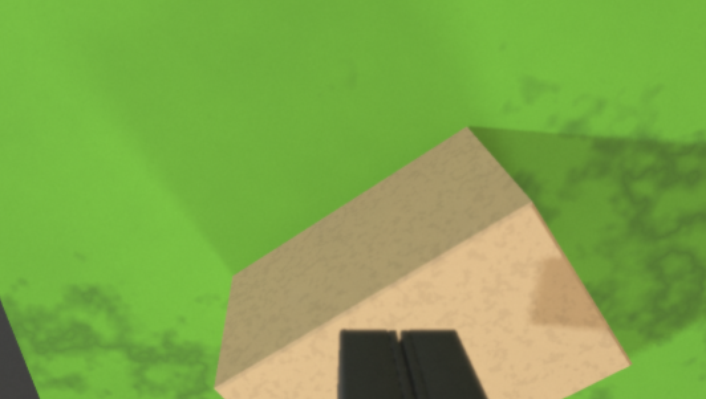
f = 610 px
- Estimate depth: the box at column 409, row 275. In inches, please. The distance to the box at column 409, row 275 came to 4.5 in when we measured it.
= 4.5
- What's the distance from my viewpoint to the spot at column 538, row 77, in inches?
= 5.8
